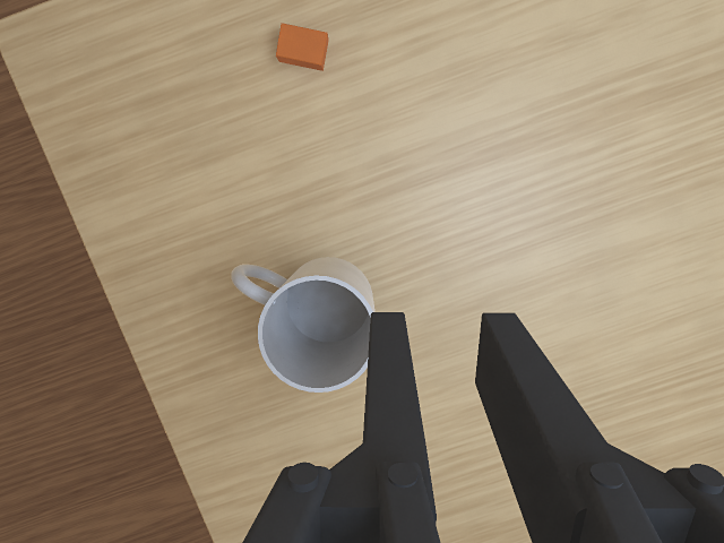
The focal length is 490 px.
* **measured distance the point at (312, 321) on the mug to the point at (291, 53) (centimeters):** 22.2
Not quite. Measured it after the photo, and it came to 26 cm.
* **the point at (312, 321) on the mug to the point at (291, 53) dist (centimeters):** 26
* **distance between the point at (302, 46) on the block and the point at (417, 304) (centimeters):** 27.4
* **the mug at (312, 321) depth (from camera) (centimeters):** 50.8
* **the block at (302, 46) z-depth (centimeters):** 45.6
